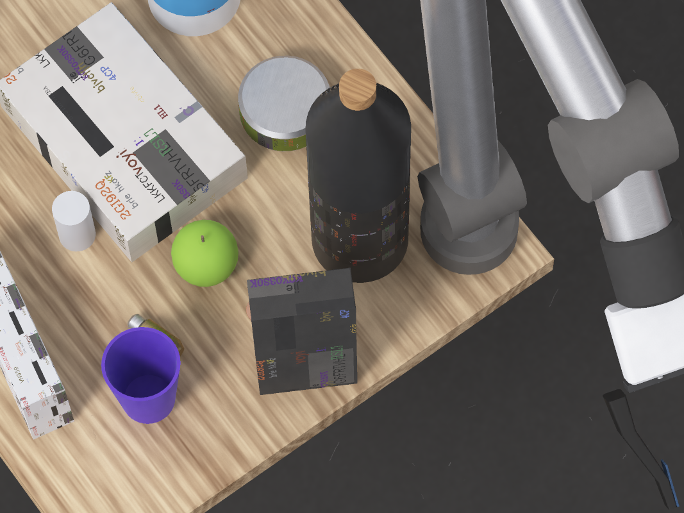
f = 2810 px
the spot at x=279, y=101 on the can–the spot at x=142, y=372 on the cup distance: 28 centimeters
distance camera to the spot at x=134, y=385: 249 centimeters
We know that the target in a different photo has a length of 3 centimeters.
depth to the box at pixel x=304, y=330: 236 centimeters
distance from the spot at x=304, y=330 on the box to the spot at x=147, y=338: 16 centimeters
